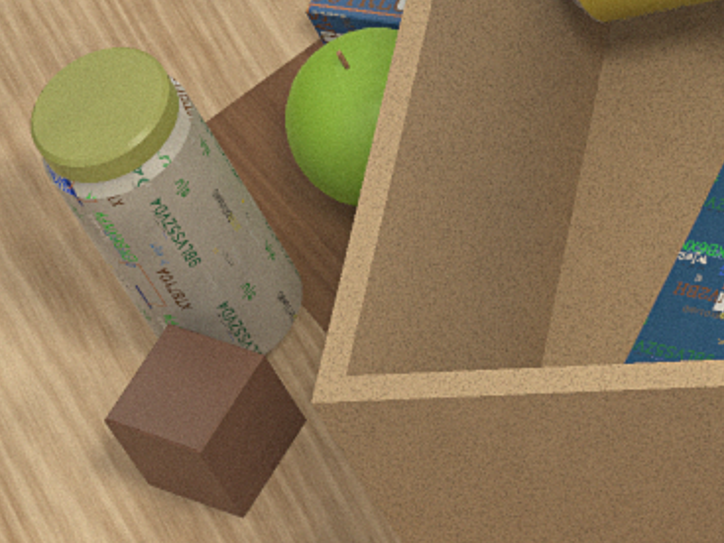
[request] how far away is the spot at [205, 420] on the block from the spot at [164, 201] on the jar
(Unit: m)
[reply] 0.09 metres.
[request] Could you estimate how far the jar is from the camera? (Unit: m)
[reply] 1.9 metres.
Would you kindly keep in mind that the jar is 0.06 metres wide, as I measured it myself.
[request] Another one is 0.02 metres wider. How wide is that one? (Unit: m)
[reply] 0.08 metres.
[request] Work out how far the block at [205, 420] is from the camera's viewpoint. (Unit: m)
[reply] 1.81 metres.
